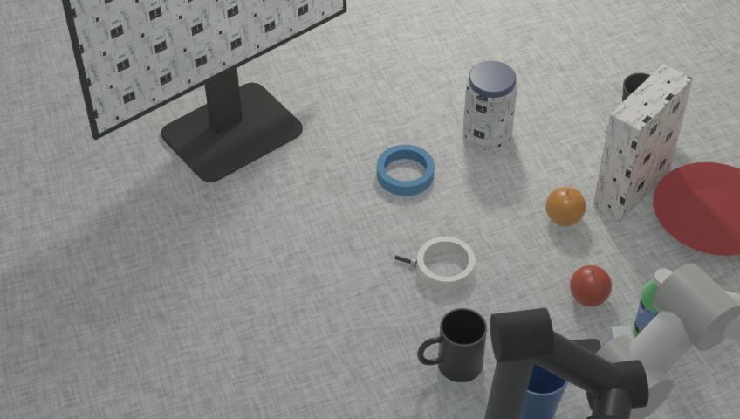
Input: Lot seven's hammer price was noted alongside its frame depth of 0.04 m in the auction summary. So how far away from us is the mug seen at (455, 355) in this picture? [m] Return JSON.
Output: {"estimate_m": 2.03}
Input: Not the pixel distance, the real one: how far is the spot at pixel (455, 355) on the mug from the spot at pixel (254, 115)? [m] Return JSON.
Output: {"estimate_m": 0.67}
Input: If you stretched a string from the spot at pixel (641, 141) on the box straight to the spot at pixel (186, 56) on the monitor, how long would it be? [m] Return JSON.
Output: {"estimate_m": 0.76}
